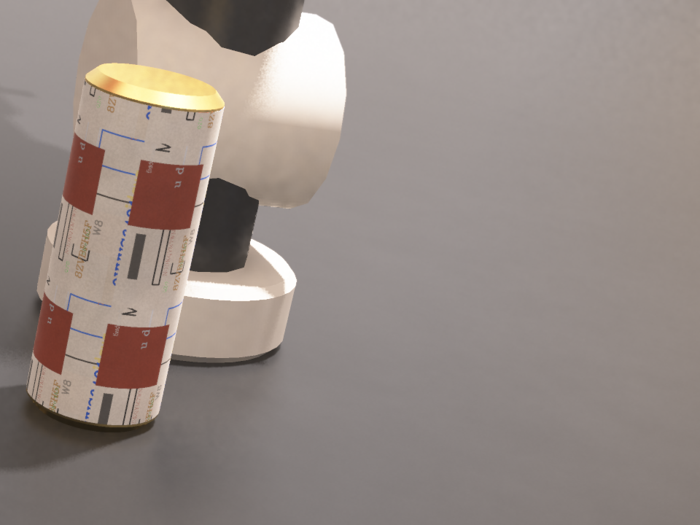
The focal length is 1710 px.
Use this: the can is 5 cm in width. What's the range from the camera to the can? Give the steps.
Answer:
Actual size ~ 5.0 cm (from the question)
Endpoints: (54, 234), (190, 263)
Size in pixels = sqrt((190 - 54)**2 + (263 - 234)**2) = 139 px
Distance from the camera = focal length * actual size / size in pixels = 1710 * 5.0 / 139 = 61.5 cm
